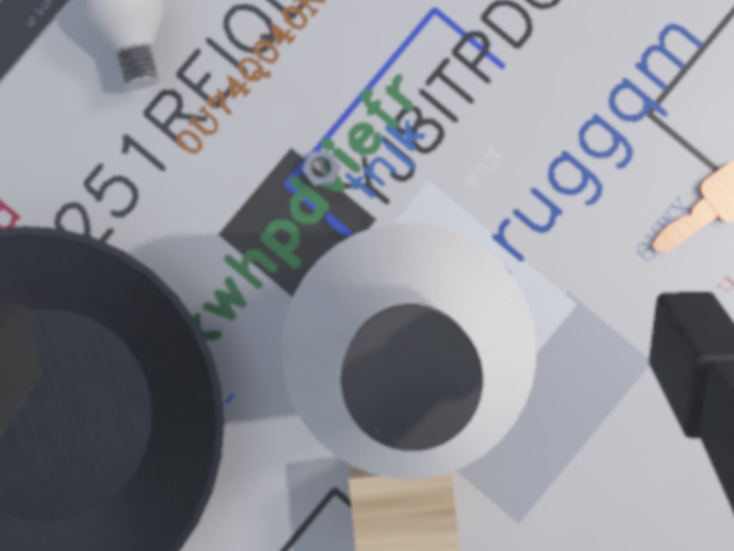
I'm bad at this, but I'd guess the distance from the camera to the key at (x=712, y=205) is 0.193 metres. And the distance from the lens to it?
~0.324 metres.
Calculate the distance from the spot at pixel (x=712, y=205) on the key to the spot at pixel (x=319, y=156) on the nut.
~0.157 metres.
